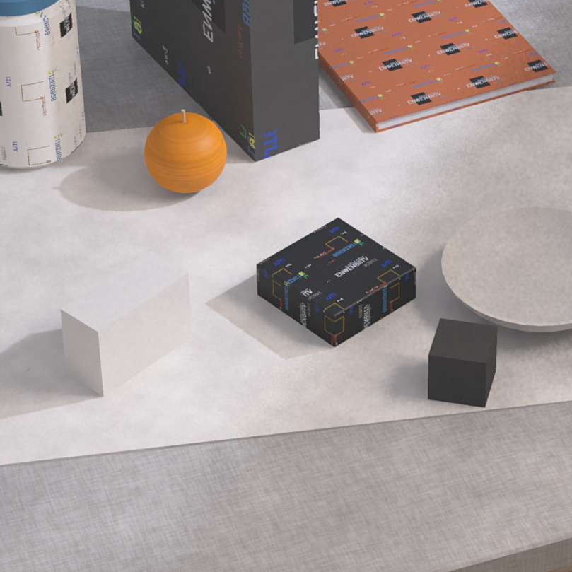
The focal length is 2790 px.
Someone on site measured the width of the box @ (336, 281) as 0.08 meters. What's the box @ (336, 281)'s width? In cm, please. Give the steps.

True size = 8.0 cm (from the question)
Answer: 8.0 cm
